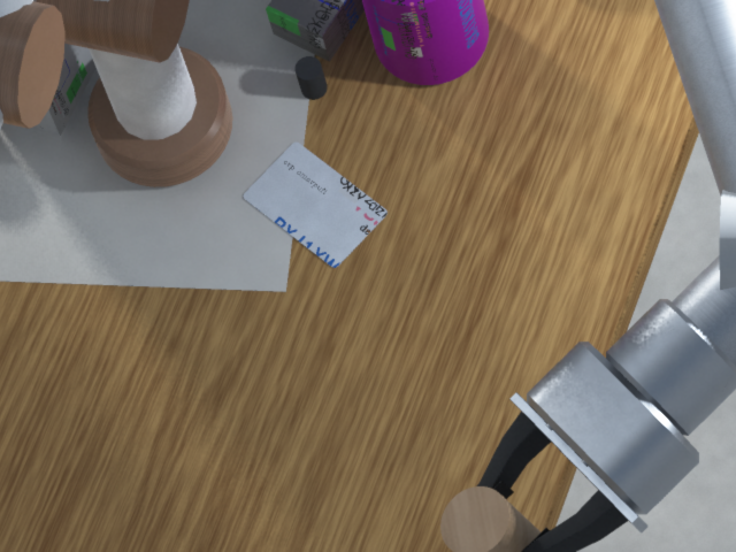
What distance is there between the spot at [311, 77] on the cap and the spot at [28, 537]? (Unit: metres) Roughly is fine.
About 0.4 m apart.

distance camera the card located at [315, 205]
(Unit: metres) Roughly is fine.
Depth: 2.5 m.

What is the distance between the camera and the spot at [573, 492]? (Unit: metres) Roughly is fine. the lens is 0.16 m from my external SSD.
Somewhere near 3.3 m.

